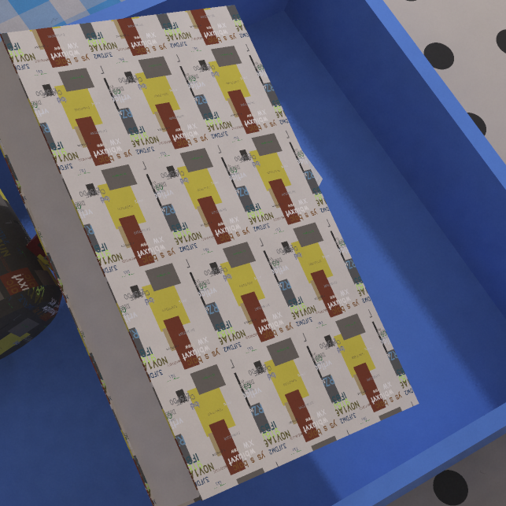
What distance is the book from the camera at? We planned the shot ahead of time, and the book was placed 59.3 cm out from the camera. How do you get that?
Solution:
Distance from the camera = 59.3 cm, as given
No estimate is needed, so the answer is 59.3 cm.
